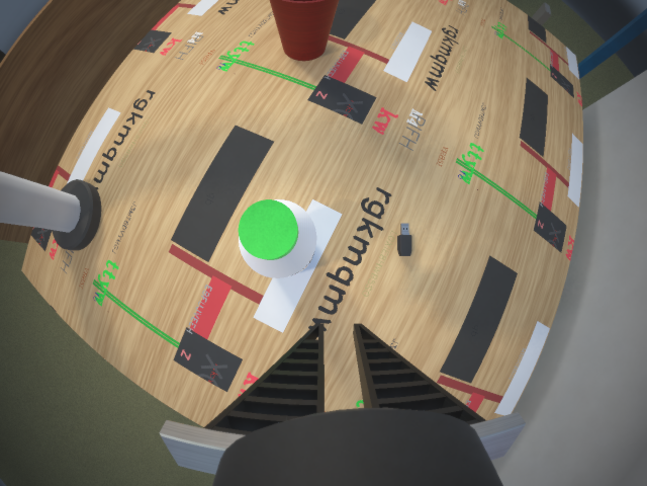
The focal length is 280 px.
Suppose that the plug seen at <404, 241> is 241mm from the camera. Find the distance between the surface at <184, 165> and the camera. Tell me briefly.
It's 246mm away.
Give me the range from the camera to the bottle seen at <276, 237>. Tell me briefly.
Depth: 121mm.
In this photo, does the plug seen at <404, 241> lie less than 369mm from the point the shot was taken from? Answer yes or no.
Yes.
